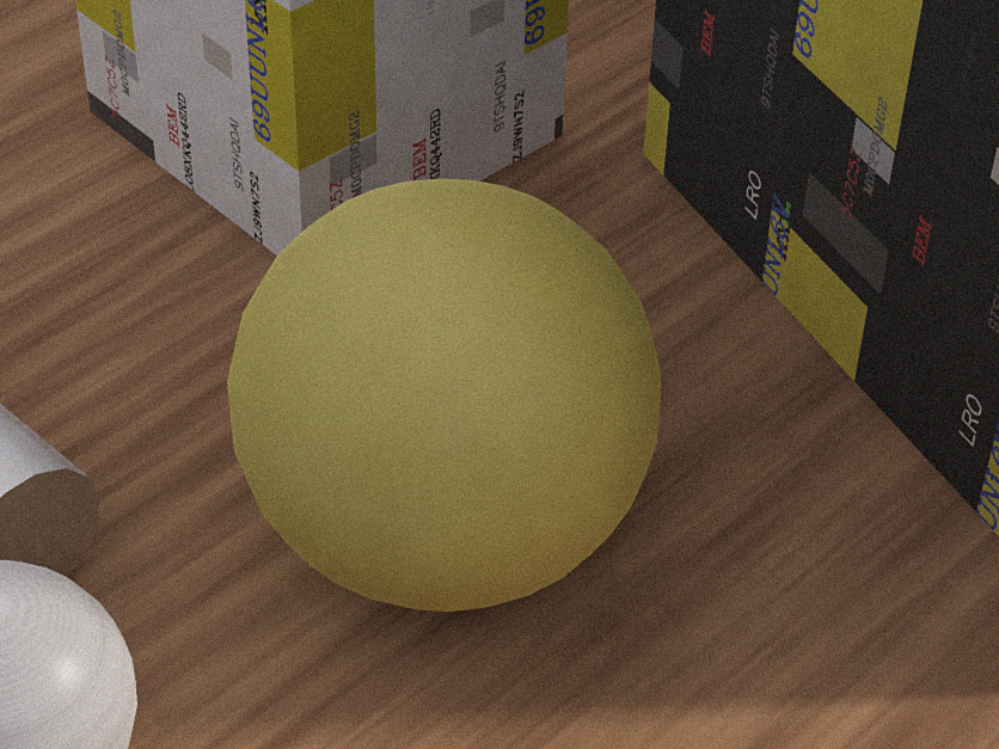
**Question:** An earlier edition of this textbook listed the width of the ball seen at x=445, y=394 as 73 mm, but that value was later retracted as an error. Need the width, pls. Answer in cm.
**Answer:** 6.4 cm

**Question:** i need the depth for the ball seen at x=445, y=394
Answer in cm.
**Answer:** 30.9 cm

